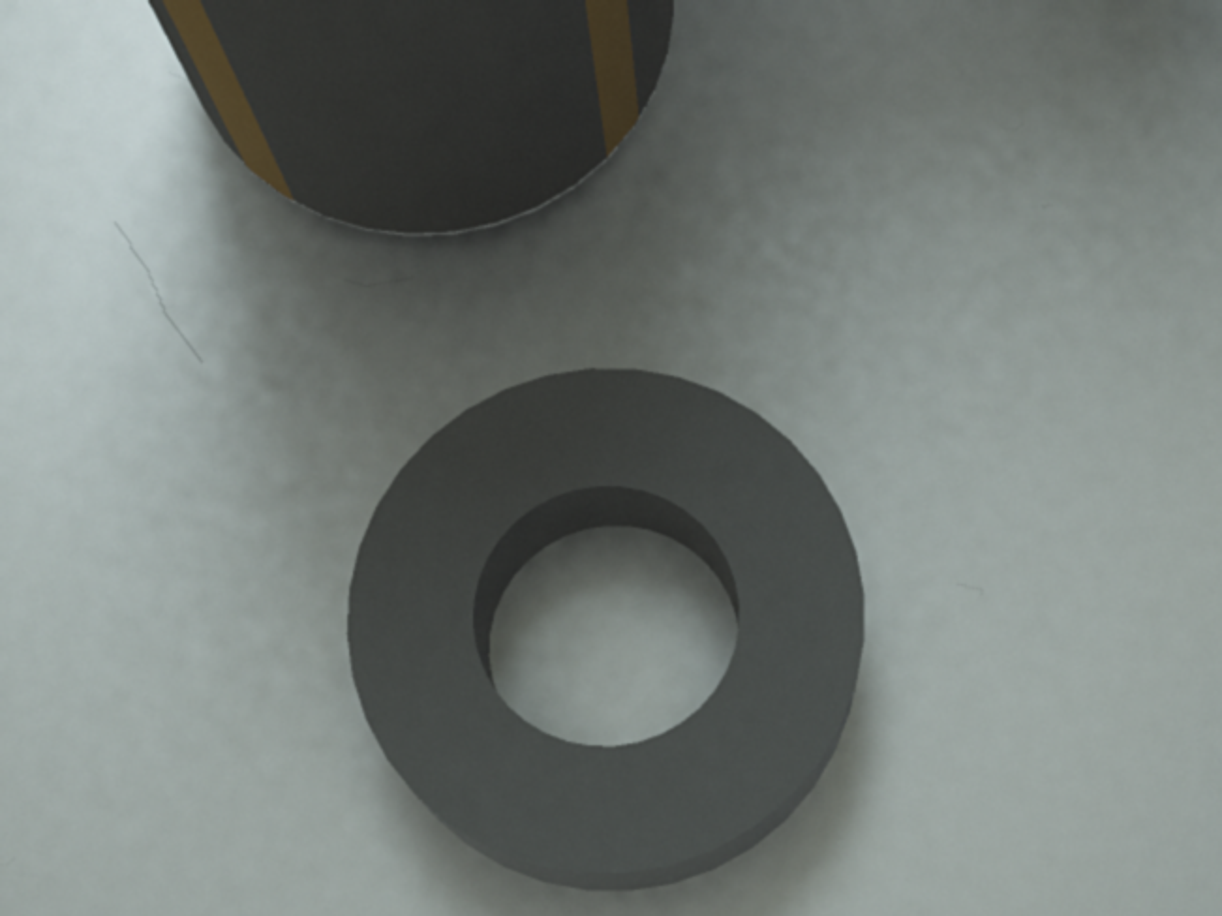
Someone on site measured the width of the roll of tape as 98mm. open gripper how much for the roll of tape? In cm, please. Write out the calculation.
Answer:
Physical size ≈ 9.8 cm (as stated)
Answer: 9.8 cm
